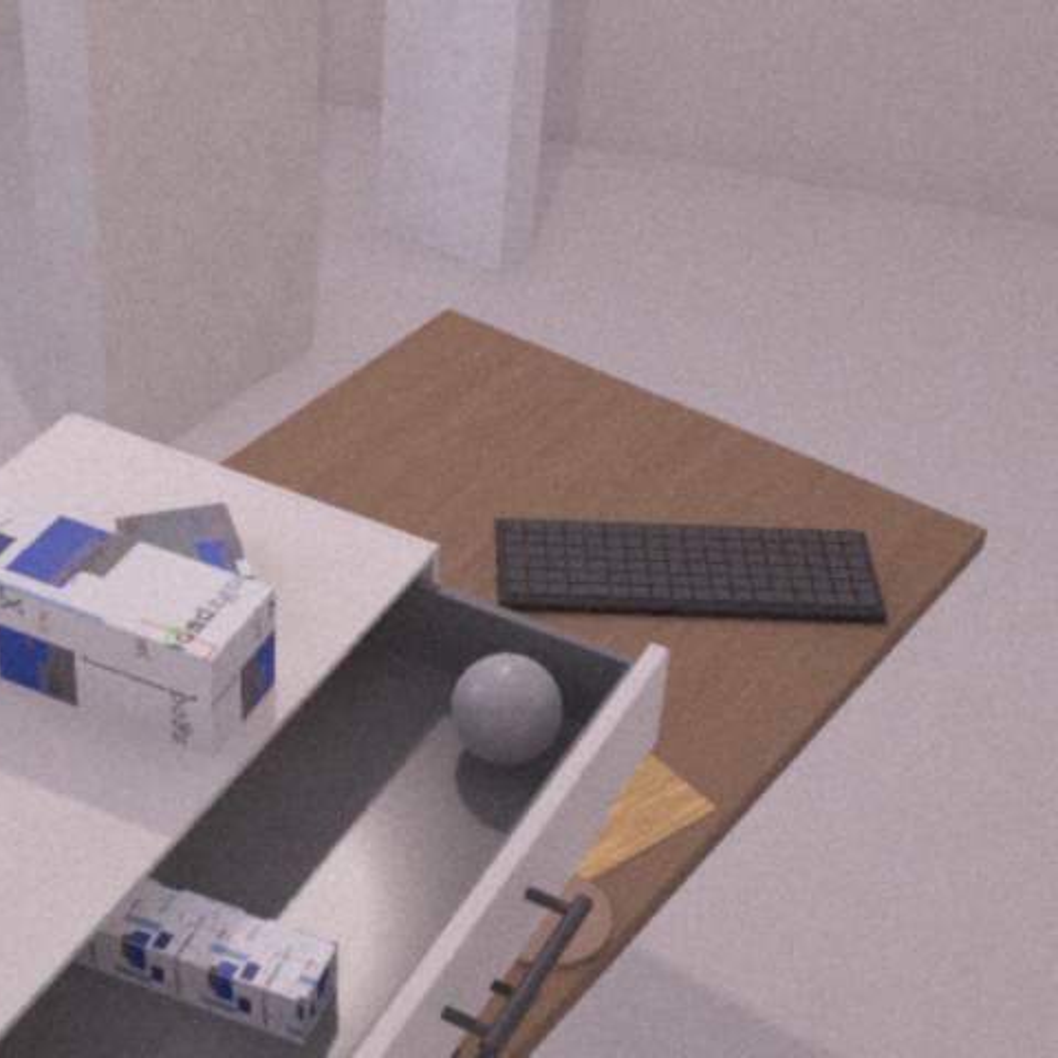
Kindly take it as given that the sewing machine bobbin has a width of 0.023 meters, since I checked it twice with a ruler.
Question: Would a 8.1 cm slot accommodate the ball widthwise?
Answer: yes

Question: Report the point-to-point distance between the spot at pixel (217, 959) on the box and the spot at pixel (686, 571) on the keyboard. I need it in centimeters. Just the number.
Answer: 96.6

